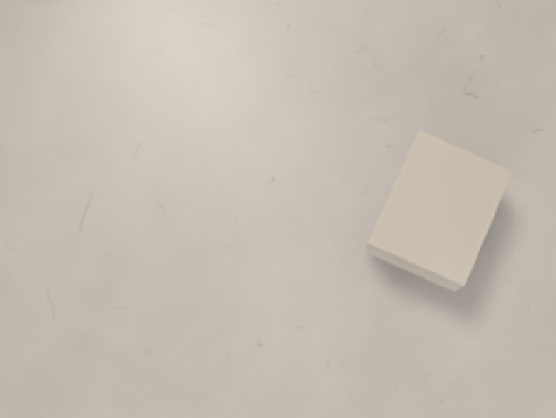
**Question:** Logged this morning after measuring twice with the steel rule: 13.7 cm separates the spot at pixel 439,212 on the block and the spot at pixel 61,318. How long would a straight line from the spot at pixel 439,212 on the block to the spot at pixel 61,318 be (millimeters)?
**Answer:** 137

